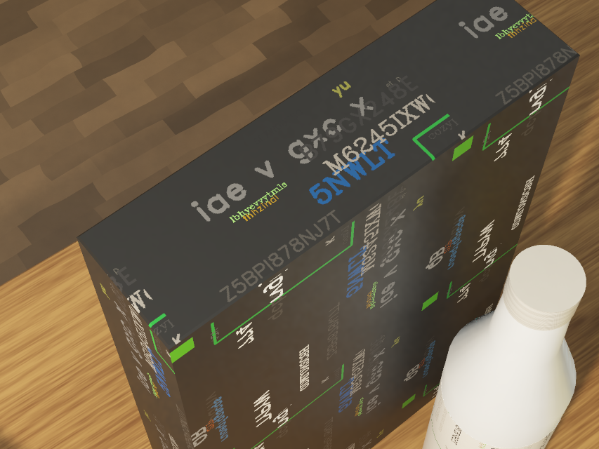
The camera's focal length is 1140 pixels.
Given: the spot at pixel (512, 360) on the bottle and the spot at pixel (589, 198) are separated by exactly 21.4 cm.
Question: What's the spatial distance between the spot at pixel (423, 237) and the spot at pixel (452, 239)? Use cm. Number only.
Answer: 2.4

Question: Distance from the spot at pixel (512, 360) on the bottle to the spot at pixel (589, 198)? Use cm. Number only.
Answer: 21.4

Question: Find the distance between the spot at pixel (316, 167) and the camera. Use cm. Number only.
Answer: 30.6

